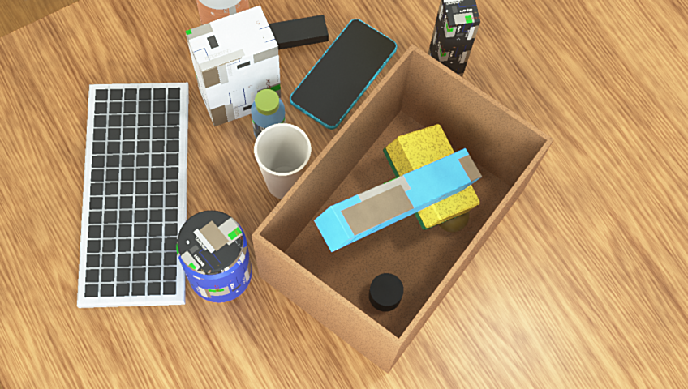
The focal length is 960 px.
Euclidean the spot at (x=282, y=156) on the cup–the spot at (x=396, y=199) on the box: 9 inches
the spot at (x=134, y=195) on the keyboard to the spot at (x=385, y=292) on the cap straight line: 13.5 inches
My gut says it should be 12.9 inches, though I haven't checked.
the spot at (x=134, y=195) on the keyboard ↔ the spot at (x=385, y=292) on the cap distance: 13.5 inches
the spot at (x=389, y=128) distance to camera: 50.1 inches
